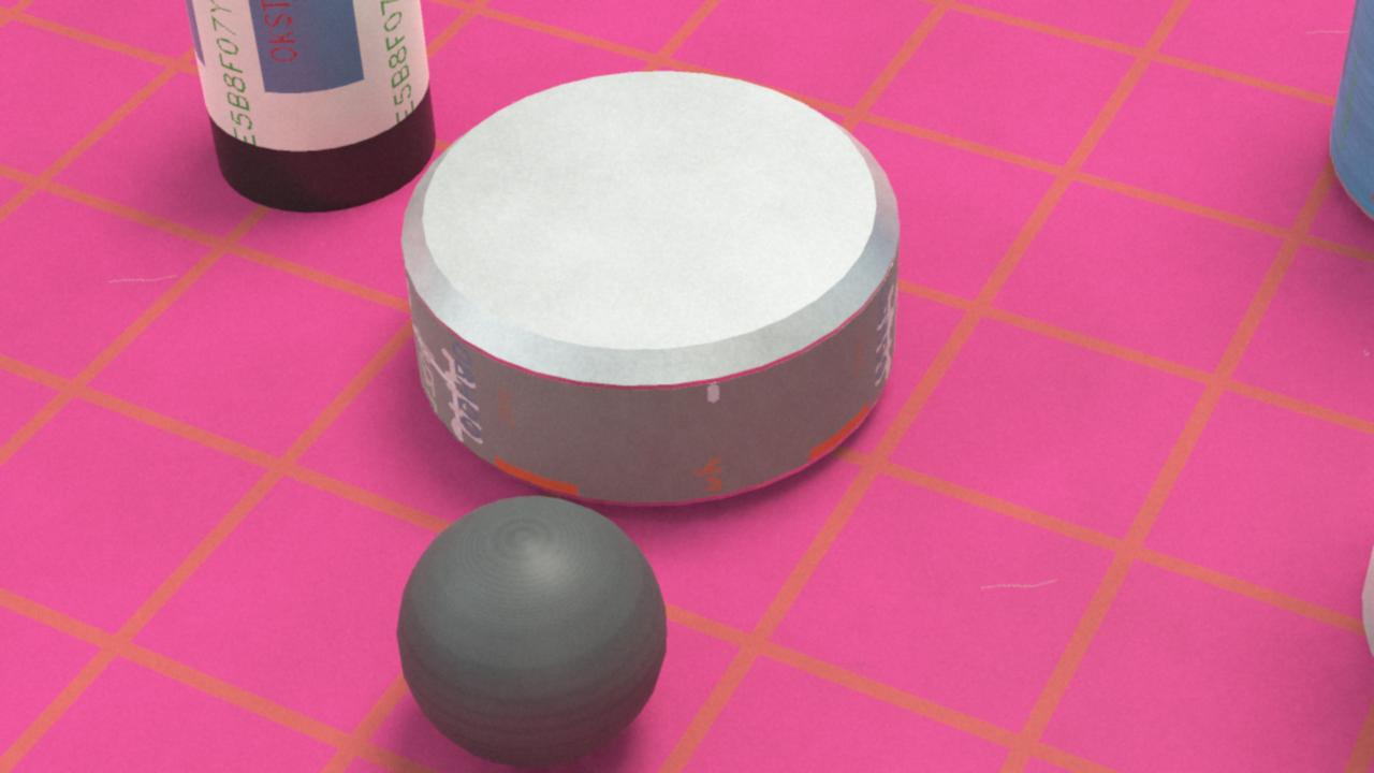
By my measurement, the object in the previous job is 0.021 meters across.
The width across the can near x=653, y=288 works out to 0.081 meters.
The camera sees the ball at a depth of 0.325 meters.
